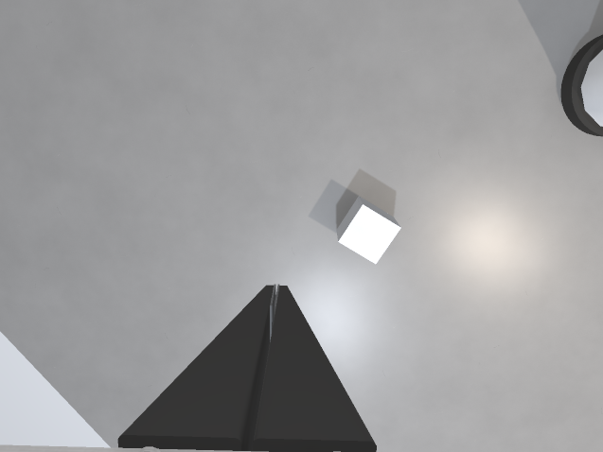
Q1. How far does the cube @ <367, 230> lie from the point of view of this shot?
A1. 38.1 cm

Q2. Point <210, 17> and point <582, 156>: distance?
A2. 36.3 cm

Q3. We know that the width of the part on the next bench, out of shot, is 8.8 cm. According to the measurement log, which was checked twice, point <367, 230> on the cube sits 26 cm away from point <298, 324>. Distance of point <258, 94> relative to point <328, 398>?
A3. 34.5 cm

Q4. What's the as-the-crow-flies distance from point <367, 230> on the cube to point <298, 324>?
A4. 26 cm

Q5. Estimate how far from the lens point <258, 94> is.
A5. 39.7 cm

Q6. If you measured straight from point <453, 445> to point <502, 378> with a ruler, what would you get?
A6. 9.9 cm

